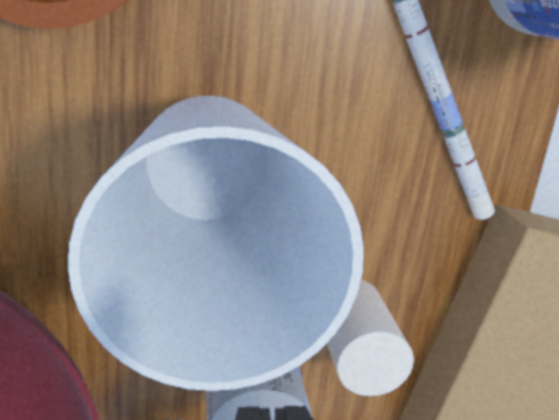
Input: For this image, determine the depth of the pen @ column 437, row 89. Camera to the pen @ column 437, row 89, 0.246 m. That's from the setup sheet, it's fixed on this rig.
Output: 0.246 m
